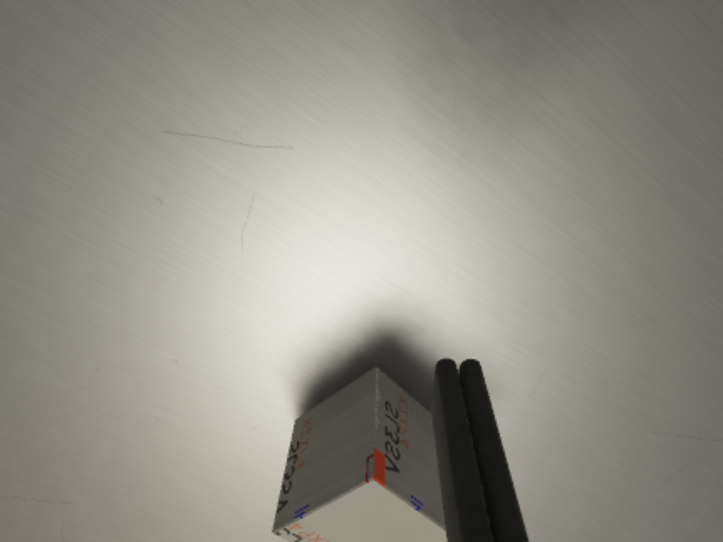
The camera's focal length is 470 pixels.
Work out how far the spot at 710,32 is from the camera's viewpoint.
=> Around 172 millimeters
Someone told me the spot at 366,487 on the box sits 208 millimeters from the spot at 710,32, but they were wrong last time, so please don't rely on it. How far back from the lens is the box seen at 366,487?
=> Around 203 millimeters
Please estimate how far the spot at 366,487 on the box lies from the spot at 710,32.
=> Around 224 millimeters
